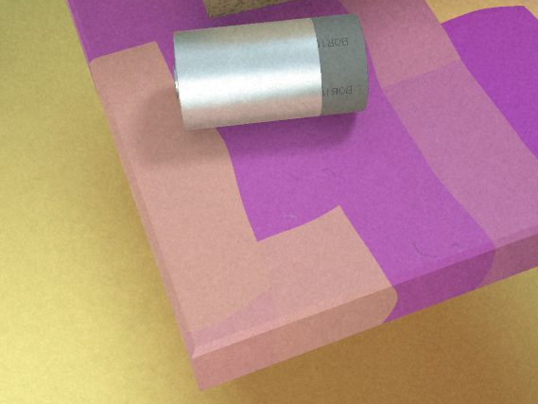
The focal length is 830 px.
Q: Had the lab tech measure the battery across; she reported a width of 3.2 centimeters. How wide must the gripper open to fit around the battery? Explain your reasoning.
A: Real span ≈ 3.2 cm (your figure)
There's nothing to calculate: the width is 3.2 cm.
